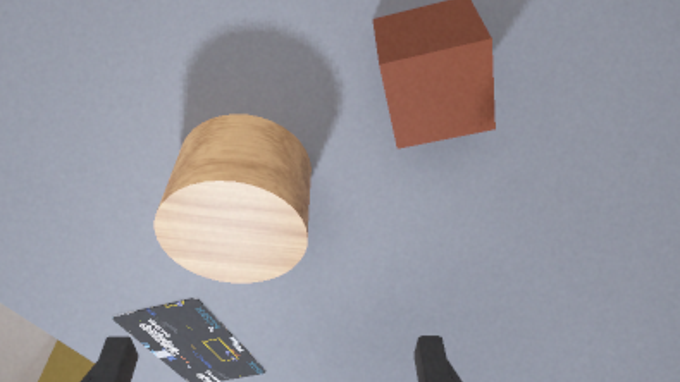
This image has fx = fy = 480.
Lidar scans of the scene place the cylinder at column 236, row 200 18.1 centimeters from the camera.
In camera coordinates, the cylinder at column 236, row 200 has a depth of 18.1 centimeters.
